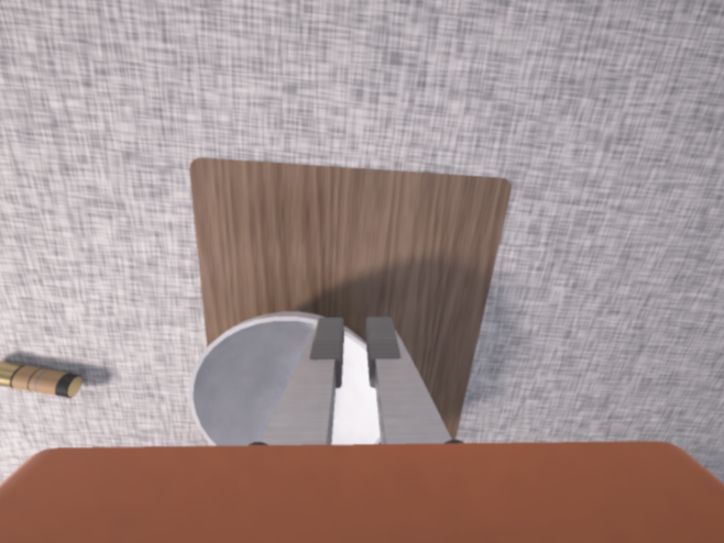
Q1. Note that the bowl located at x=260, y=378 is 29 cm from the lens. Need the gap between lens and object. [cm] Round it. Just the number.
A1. 29

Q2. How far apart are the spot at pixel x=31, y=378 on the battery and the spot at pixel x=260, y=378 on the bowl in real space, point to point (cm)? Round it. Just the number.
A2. 18

